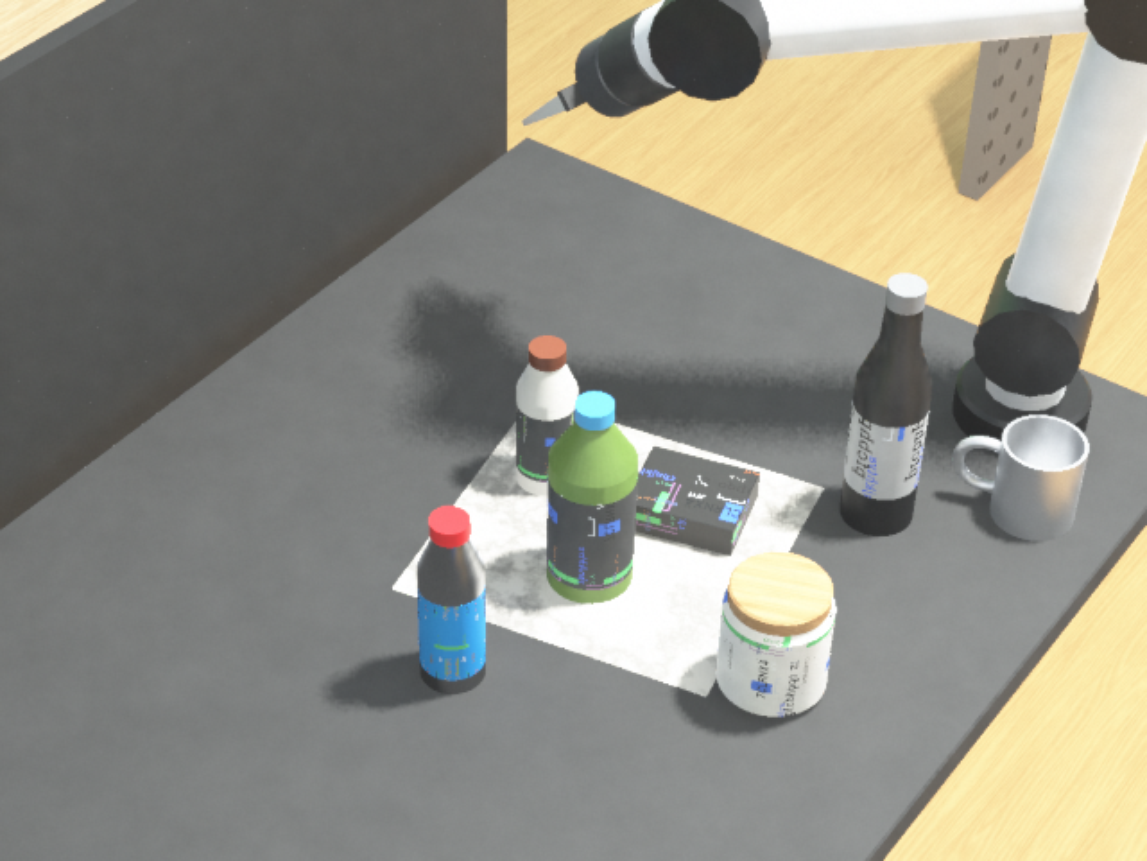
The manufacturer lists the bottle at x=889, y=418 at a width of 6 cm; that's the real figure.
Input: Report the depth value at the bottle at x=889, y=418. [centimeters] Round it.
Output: 187 cm.
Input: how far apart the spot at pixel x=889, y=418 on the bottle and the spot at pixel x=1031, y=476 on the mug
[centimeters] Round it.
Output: 14 cm.
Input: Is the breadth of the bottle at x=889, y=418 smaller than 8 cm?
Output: Yes.
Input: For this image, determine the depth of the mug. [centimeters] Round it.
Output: 191 cm.
